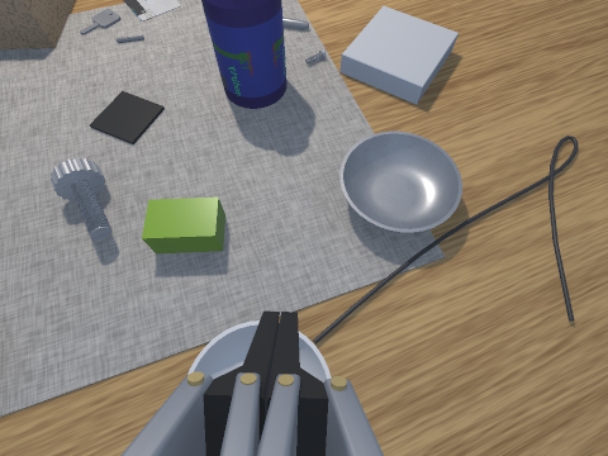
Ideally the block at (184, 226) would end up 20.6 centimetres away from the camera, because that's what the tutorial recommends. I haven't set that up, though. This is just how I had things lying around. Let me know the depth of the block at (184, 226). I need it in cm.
roughly 28.2 centimetres

